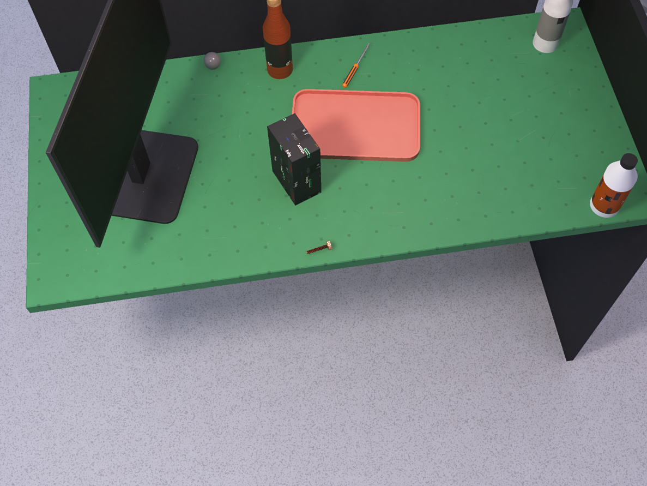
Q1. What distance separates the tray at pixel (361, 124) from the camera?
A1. ~186 centimeters

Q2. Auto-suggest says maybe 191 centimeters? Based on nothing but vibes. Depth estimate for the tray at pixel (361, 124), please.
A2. ~186 centimeters

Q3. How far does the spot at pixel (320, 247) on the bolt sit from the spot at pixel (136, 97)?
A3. ~47 centimeters

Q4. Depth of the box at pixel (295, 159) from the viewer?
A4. ~162 centimeters

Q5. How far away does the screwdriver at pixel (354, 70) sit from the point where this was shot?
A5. ~192 centimeters

